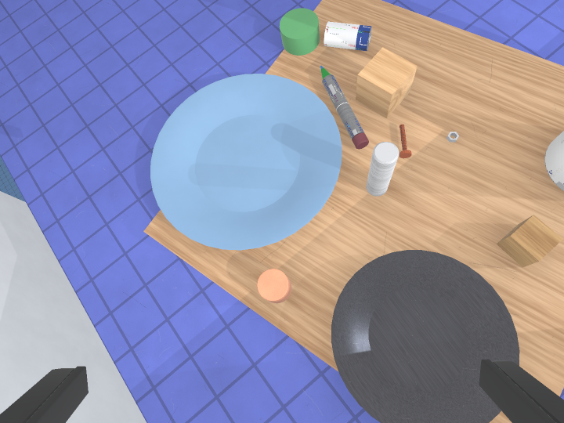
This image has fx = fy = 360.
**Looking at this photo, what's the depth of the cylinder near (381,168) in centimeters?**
roughly 30.6 cm

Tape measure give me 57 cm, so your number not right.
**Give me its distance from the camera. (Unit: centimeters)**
57 cm

